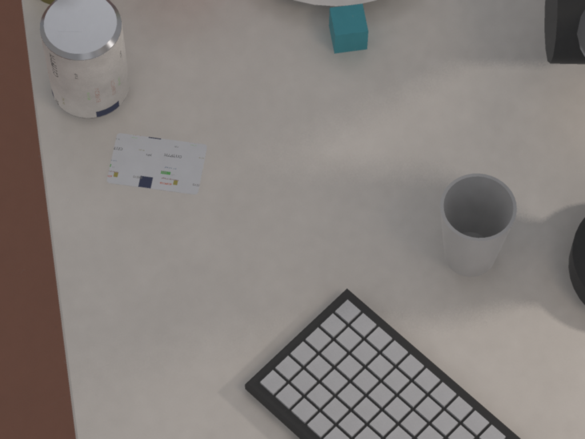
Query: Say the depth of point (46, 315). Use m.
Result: about 2.6 m
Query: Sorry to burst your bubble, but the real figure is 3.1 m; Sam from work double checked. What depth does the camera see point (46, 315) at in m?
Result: 3.1 m
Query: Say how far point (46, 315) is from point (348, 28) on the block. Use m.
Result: about 1.05 m
